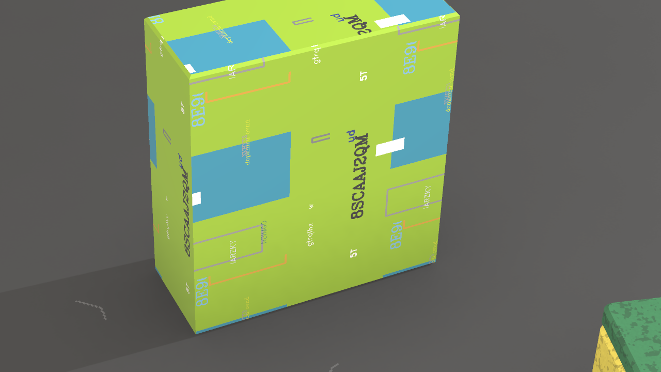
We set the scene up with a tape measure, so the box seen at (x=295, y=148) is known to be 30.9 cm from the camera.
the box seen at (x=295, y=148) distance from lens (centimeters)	30.9
